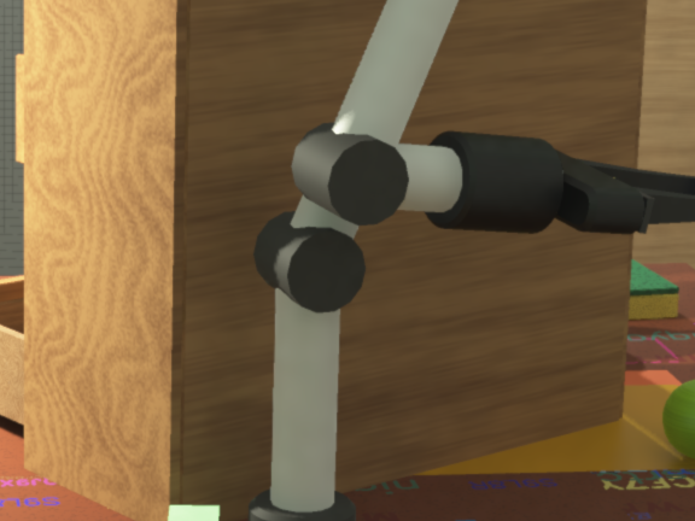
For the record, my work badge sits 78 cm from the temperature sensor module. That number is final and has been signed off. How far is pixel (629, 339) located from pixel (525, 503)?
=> 44 cm
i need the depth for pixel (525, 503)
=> 170 cm
